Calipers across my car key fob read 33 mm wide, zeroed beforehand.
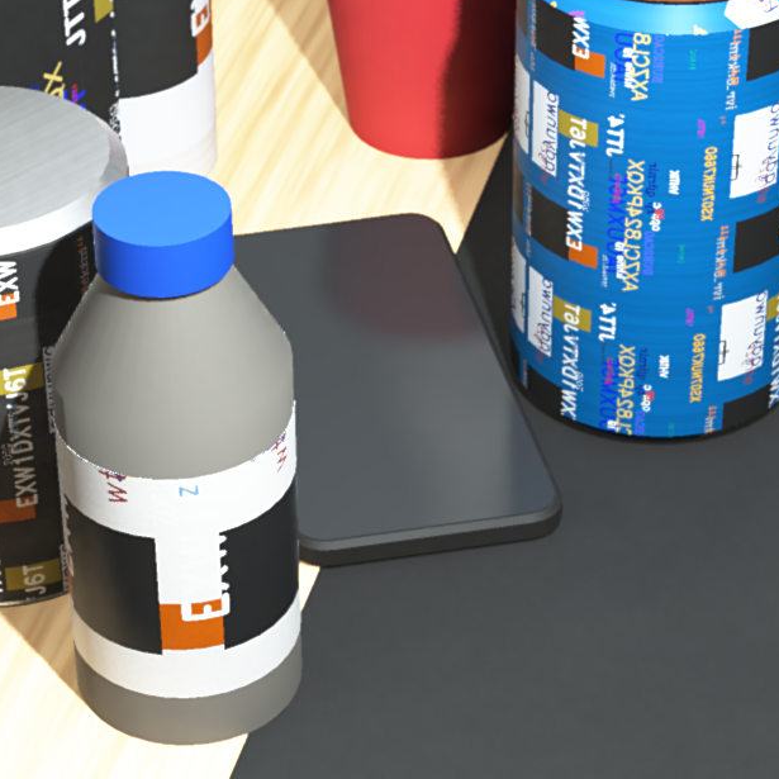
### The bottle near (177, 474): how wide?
53 mm

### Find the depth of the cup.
856 mm

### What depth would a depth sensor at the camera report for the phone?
786 mm

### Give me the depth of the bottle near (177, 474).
650 mm

